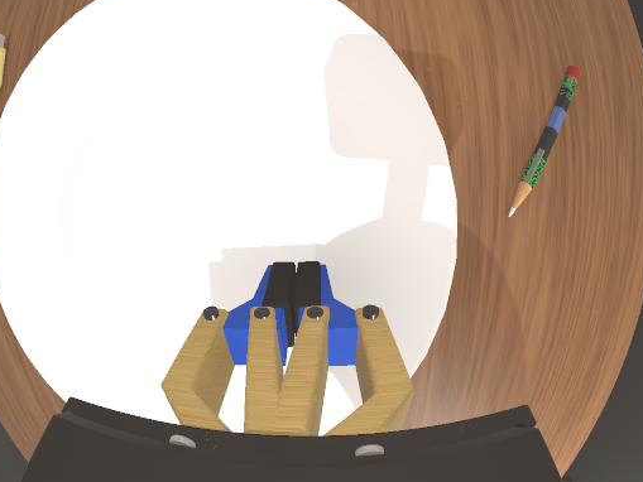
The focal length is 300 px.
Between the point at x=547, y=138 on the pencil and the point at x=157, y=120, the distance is 0.18 meters.
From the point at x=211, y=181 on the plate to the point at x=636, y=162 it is 0.27 meters.
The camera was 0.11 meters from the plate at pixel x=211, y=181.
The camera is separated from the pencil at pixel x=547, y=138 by 0.11 meters.
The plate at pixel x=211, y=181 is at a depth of 0.11 meters.
